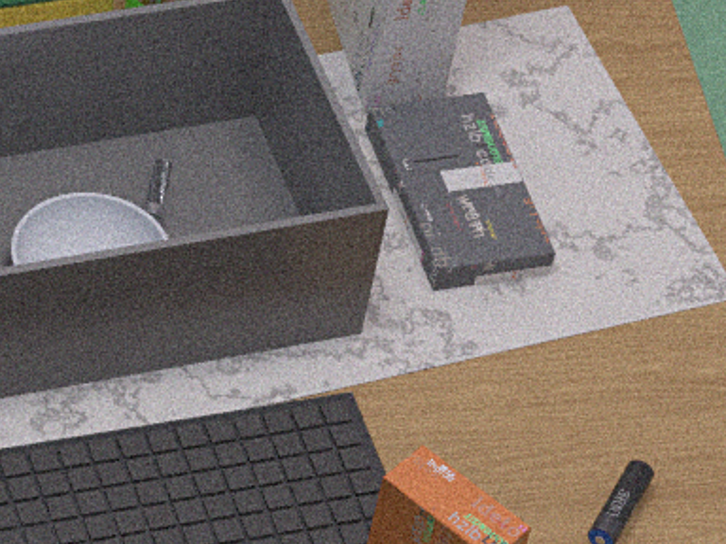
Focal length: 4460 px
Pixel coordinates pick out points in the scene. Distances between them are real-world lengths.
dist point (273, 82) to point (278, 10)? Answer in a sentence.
A straight line from point (273, 82) to point (278, 10) would be 0.06 m long.
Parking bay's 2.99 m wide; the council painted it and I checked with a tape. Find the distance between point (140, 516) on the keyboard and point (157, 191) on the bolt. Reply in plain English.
Straight-line distance, point (140, 516) on the keyboard to point (157, 191) on the bolt: 0.27 m.
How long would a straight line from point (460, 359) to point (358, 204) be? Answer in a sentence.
Point (460, 359) and point (358, 204) are 0.13 m apart.
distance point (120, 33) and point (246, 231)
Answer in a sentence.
Measured in 3D, the distance from point (120, 33) to point (246, 231) is 0.19 m.
